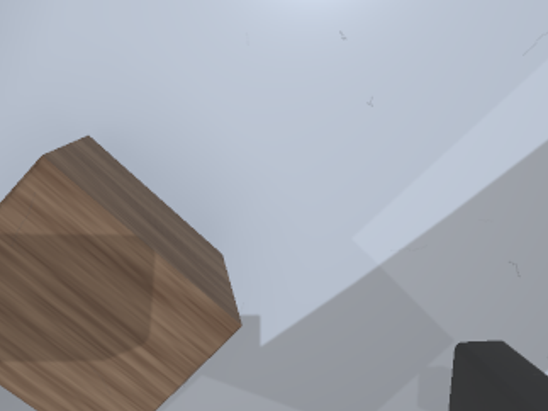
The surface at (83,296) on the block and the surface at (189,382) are 0.093 m apart.
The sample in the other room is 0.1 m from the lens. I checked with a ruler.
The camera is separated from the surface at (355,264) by 0.19 m.
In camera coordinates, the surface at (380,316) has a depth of 0.198 m.
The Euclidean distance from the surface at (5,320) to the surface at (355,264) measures 0.128 m.
